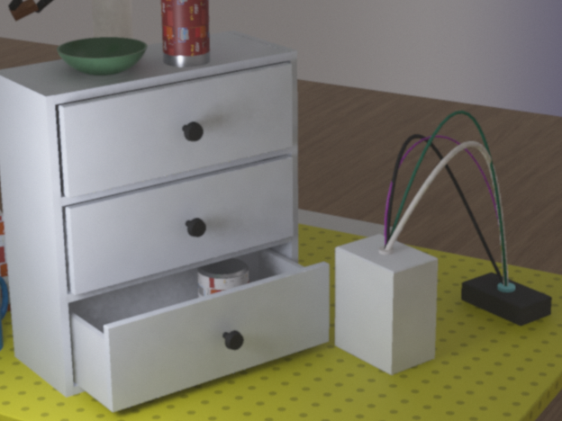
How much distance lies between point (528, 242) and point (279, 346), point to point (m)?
3.12 metres
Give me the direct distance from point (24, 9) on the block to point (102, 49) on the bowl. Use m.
0.98 metres
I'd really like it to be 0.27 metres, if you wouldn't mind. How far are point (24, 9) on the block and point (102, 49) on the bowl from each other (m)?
0.98 metres
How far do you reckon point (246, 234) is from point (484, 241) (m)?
0.41 metres
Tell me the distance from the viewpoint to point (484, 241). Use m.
2.23 metres
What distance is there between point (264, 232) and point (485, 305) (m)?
0.39 metres
